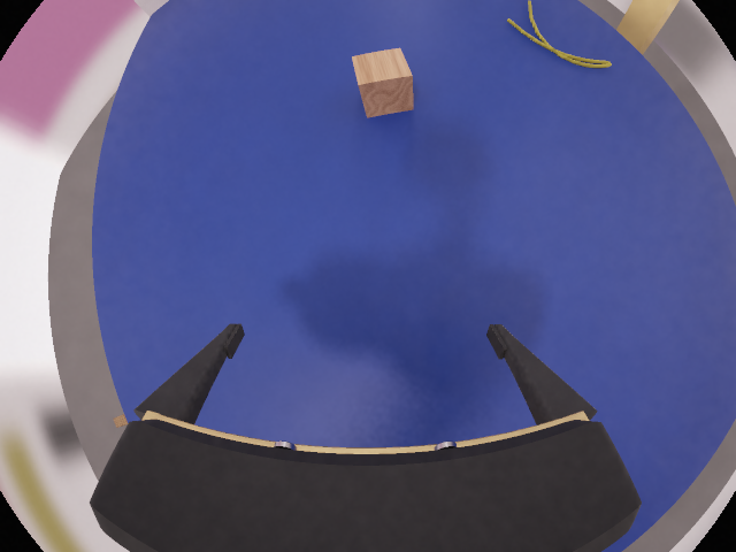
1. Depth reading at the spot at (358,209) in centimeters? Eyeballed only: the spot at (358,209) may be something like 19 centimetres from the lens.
15 centimetres.
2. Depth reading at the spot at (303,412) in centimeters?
15 centimetres.
